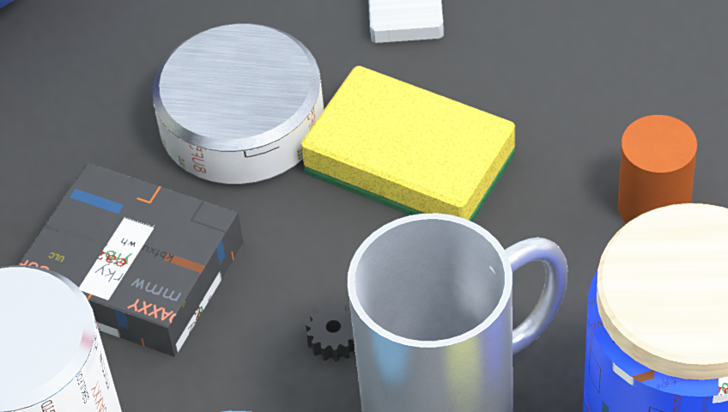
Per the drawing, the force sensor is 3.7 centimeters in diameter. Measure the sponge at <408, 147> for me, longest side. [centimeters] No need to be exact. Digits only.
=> 9
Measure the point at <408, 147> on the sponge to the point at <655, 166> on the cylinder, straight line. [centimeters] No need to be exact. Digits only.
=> 12
